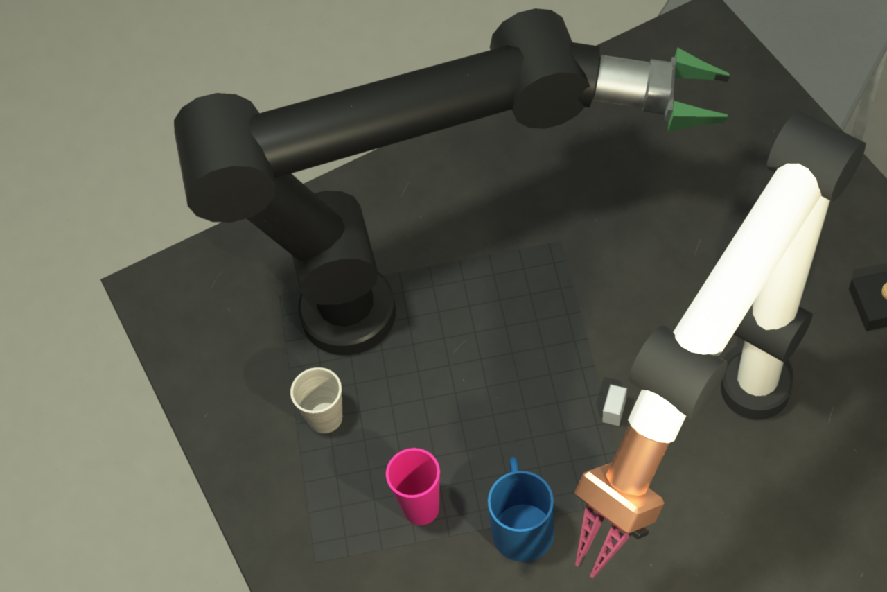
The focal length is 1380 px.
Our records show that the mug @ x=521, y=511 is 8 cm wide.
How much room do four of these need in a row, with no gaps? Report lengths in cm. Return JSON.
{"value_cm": 32}

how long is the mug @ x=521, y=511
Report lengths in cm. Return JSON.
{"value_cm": 11}

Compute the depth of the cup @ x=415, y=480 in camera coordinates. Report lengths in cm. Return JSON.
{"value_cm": 174}

